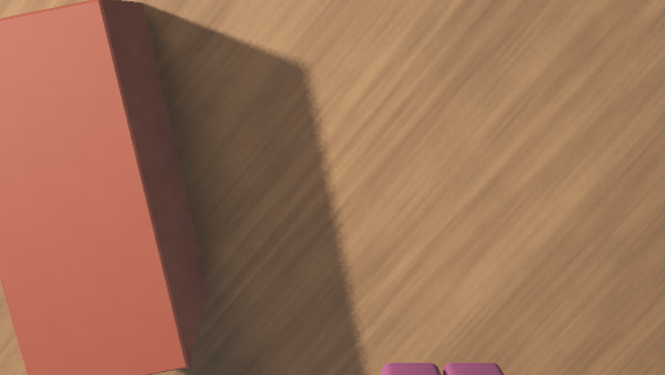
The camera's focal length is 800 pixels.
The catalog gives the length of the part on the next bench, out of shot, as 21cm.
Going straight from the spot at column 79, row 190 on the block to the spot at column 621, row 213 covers 18.7cm.
